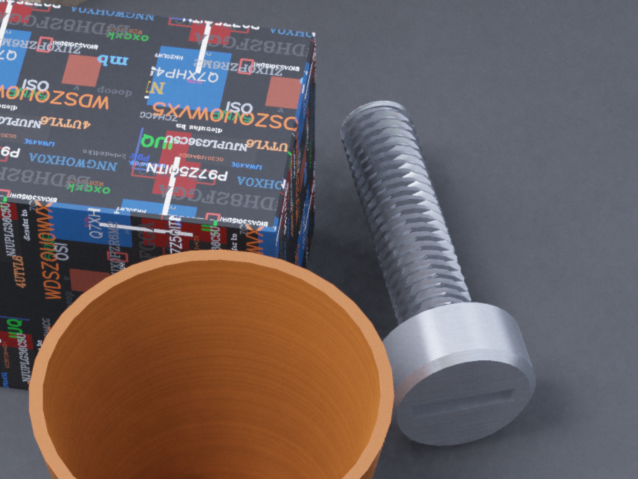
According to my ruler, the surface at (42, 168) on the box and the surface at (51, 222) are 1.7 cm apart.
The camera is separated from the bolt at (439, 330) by 89.1 cm.
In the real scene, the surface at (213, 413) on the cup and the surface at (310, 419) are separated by 3.4 cm, point to point.
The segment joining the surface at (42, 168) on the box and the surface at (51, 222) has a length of 1.7 cm.
